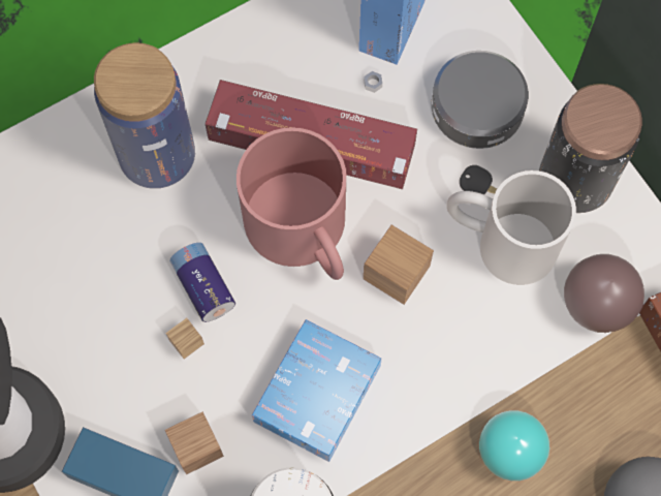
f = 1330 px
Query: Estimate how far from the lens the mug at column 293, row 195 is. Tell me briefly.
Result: Approximately 118 cm.
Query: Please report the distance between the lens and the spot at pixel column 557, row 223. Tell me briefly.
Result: 114 cm.
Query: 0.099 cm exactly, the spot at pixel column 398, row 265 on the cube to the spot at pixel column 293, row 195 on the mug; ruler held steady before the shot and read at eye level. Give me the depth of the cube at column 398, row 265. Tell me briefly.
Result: The cube at column 398, row 265 sits about 111.7 cm away.
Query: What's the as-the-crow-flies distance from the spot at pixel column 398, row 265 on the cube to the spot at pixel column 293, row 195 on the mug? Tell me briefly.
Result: That 0.099 cm doesn't fit this picture. I'd estimate 12.5 cm.
